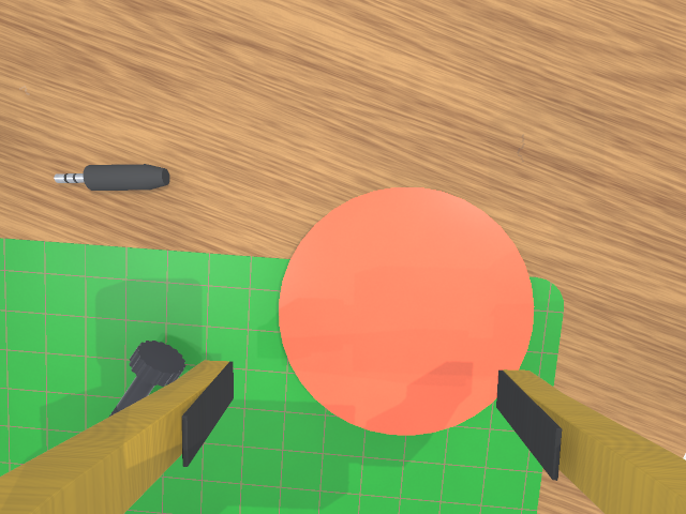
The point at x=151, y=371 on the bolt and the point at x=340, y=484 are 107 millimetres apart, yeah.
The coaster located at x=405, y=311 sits 174 millimetres from the camera.
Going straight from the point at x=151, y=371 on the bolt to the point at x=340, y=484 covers 107 millimetres.
